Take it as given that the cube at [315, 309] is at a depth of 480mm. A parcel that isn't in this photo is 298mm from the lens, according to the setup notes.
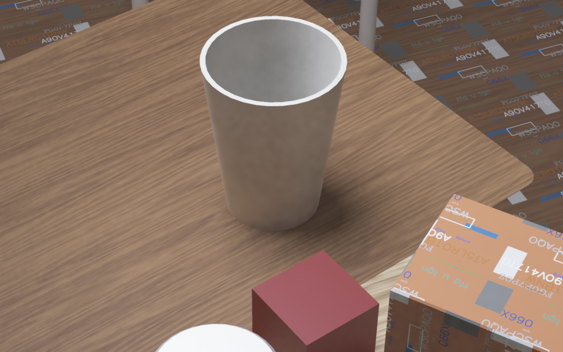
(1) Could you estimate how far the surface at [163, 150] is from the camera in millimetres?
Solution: ~601 millimetres.
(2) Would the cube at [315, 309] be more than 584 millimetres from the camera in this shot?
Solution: No.
